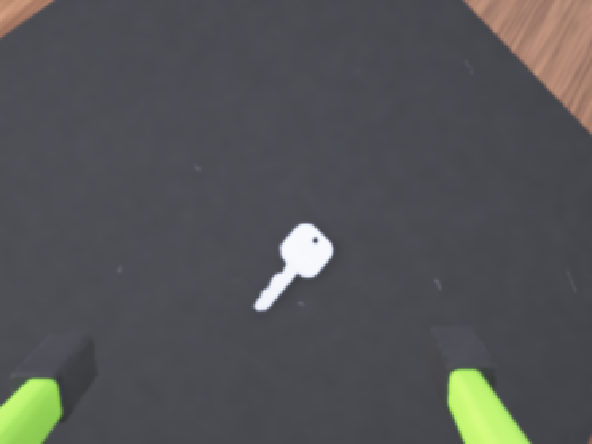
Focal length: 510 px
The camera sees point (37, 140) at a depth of 9.2 in.
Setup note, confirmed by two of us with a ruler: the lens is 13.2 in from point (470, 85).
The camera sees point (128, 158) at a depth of 10.4 in.
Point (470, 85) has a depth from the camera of 13.2 in.
